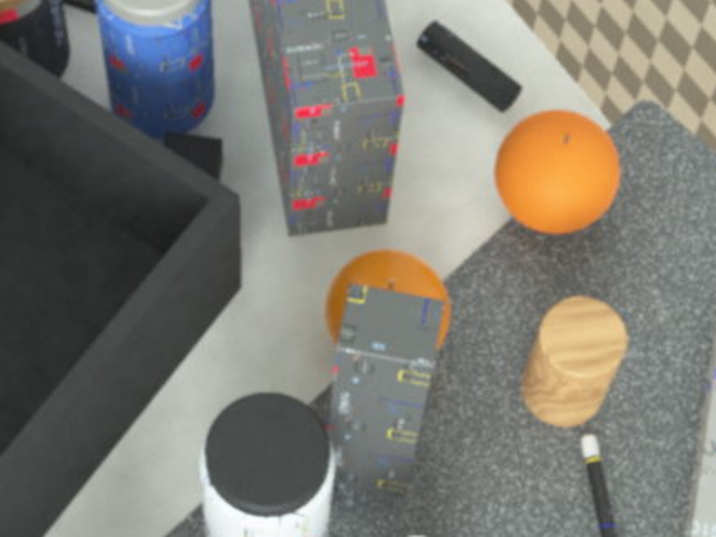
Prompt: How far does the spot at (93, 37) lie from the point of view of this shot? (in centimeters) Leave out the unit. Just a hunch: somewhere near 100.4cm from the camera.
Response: 118.7

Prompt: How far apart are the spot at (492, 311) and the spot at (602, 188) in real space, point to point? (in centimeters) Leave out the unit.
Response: 9.7

